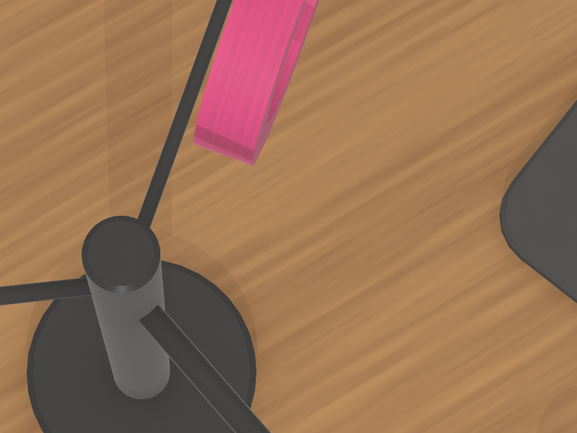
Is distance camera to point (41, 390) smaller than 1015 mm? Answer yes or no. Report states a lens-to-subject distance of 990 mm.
Yes.
